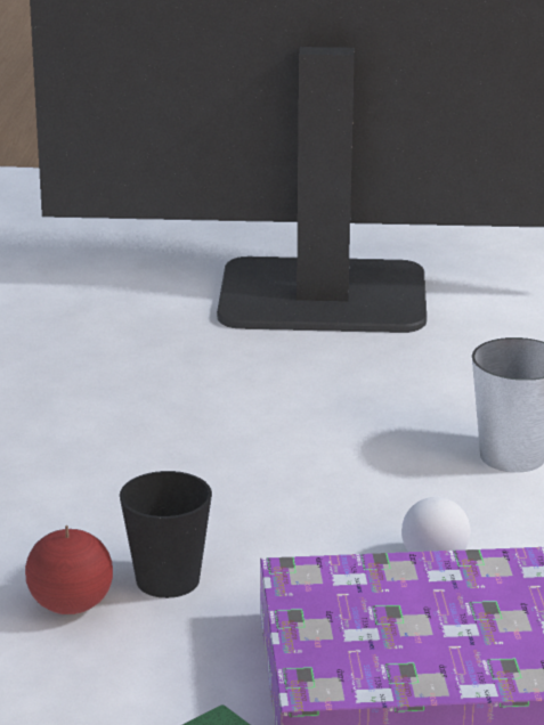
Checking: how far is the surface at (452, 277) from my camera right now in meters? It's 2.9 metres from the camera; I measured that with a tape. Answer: 2.9
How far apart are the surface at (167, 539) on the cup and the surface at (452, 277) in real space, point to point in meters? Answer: 0.97
